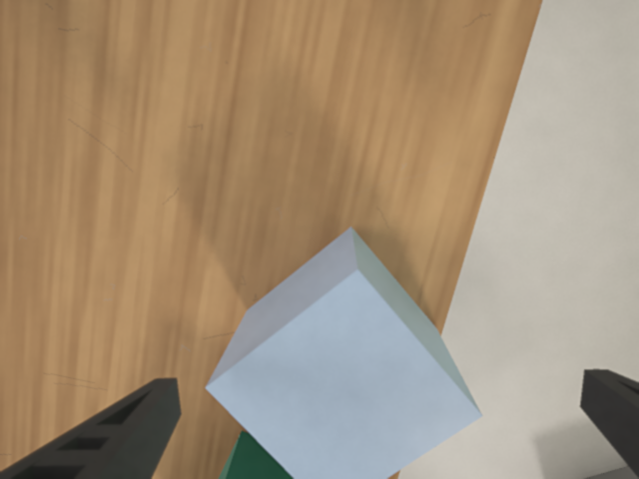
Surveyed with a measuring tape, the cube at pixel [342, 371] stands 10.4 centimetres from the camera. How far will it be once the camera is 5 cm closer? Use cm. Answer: Going by the figure you gave, it's 5.4 cm.
